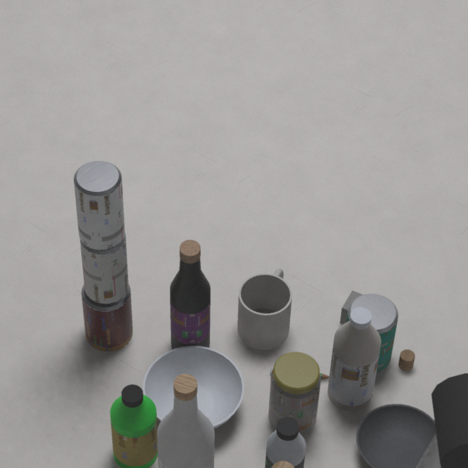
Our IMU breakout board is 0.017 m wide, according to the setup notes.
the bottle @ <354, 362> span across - 0.06 m
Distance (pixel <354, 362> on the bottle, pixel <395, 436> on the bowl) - 0.14 m
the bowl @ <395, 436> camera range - 2.11 m
